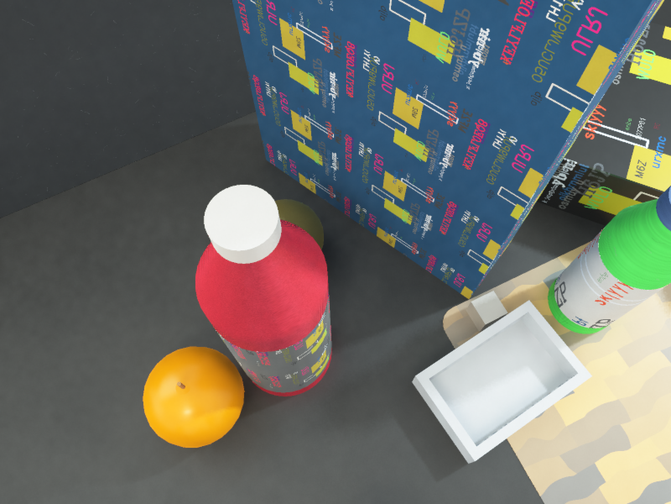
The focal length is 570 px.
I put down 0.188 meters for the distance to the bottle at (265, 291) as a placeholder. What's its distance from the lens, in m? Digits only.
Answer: 0.255
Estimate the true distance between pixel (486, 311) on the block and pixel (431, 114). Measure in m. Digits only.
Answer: 0.174
